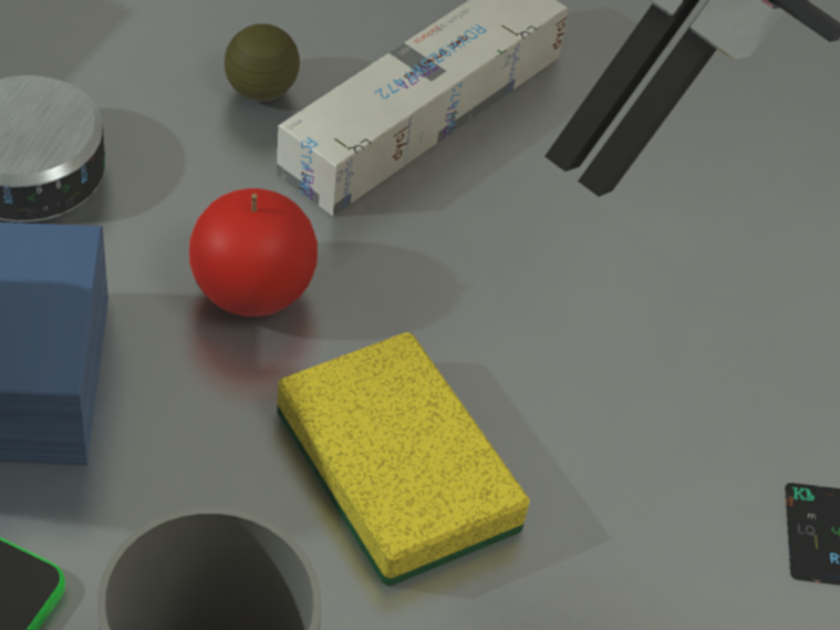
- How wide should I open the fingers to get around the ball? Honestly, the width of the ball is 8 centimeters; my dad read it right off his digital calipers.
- 8 centimeters
